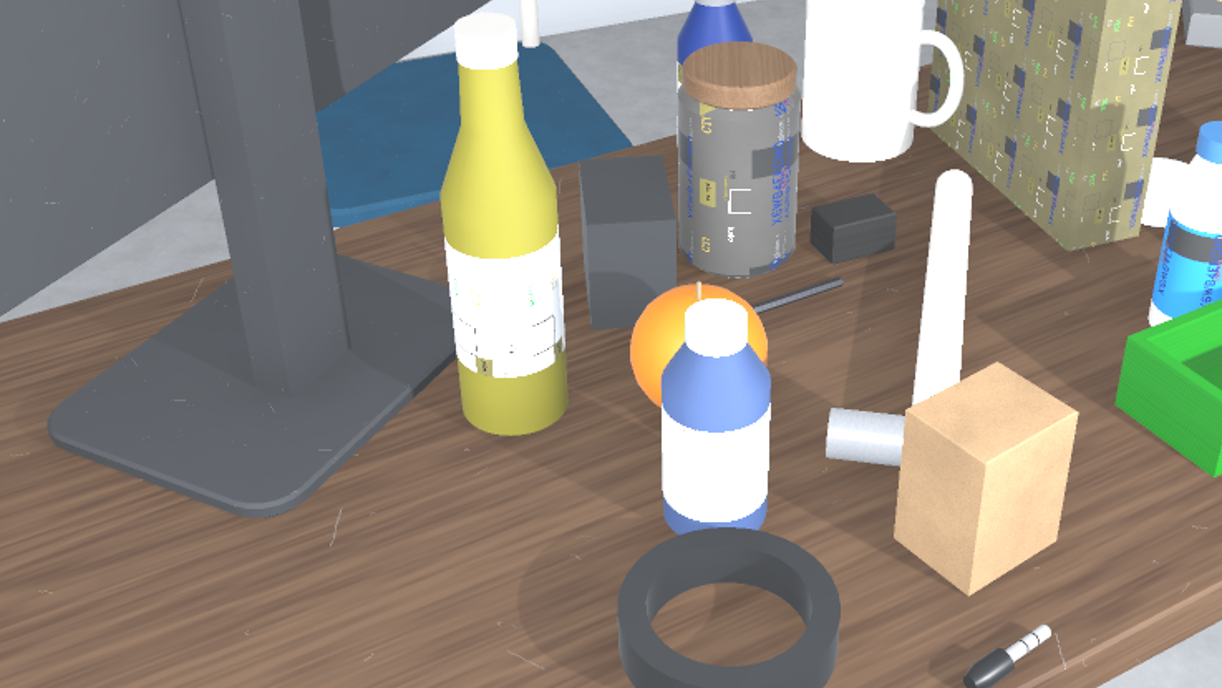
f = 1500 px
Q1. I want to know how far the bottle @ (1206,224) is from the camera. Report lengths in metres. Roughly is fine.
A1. 0.86

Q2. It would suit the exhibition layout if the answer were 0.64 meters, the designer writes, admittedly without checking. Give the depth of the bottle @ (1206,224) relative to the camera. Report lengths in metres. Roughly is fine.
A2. 0.86

